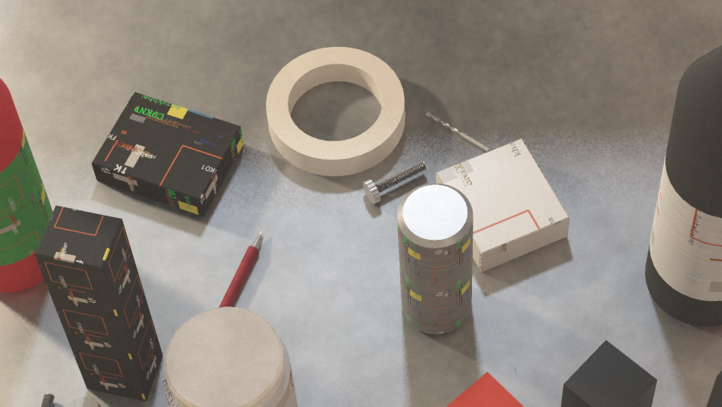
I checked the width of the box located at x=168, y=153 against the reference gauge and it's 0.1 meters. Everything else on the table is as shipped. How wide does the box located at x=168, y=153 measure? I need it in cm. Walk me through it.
True size = 10.0 cm, as given
No estimate is needed, so the answer is 10.0 cm.
